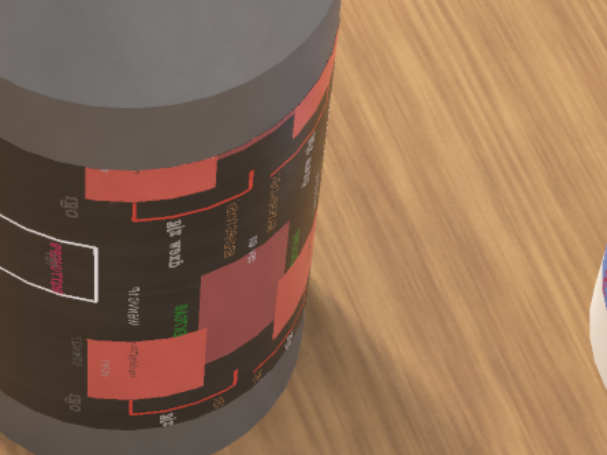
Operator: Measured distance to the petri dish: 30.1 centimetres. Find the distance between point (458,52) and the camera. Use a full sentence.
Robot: Seen from the camera, point (458,52) lies at a depth of 49.3 centimetres.
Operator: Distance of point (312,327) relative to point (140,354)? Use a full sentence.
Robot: Taking depth into account, point (140,354) and point (312,327) are 5.8 centimetres apart.
